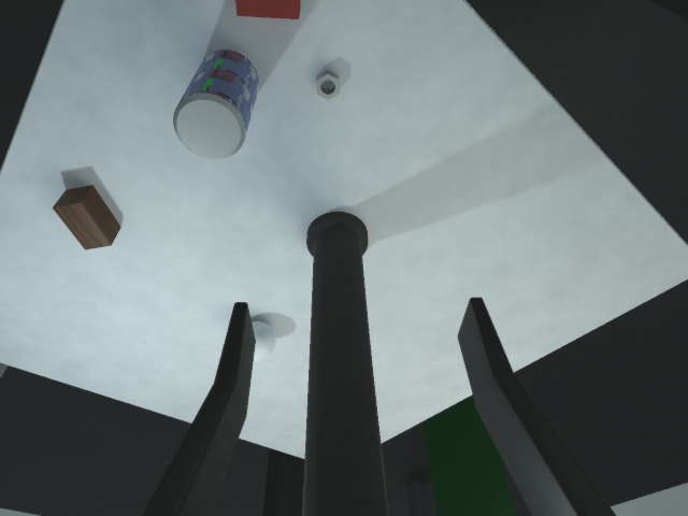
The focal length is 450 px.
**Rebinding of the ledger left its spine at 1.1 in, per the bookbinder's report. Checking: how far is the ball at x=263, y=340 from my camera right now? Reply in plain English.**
The distance from the camera to the ball at x=263, y=340 is 29.6 in.

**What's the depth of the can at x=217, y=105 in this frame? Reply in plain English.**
The z-distance from the camera to the can at x=217, y=105 is 15.8 in.

